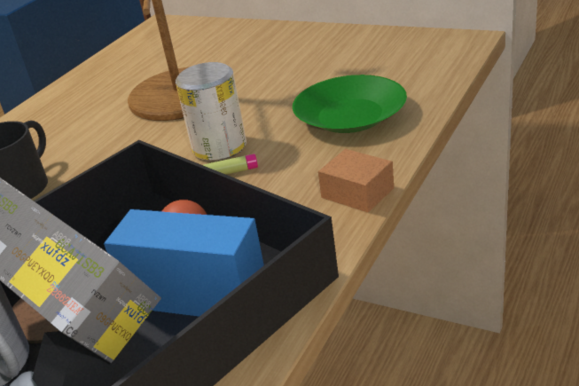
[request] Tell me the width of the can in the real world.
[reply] 7.1 centimeters
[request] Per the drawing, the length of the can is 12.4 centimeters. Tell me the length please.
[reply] 12.4 centimeters
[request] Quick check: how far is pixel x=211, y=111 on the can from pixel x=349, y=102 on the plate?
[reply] 22 centimeters
